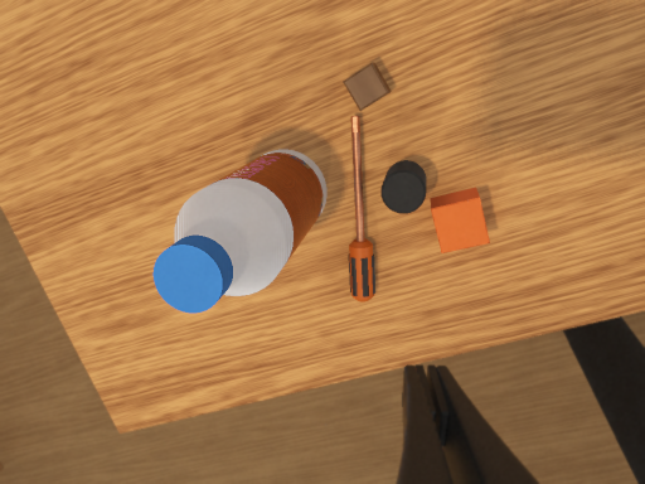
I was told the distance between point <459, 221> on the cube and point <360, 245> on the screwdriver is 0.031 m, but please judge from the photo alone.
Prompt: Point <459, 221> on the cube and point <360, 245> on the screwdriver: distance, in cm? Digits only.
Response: 6.7

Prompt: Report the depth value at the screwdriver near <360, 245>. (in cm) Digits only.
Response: 36.5

